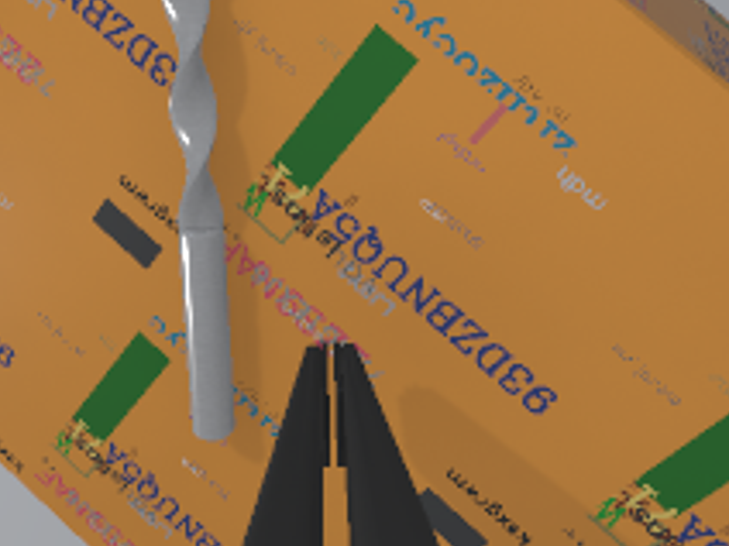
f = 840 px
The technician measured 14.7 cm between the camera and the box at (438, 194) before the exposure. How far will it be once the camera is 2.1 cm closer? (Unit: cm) 12.6
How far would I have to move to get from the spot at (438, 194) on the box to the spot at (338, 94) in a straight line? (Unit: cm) 2.5
